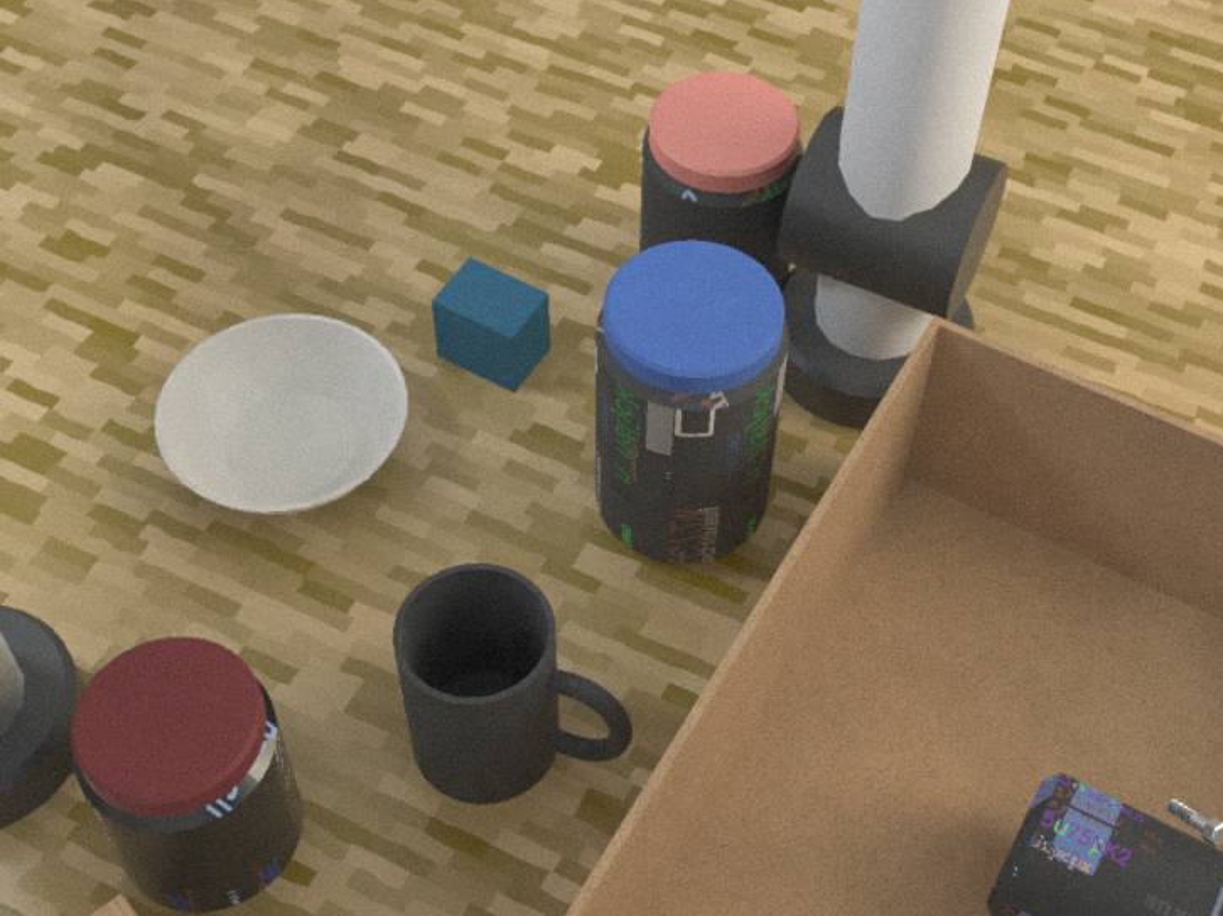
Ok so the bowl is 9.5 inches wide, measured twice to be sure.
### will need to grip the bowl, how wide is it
9.5 inches.

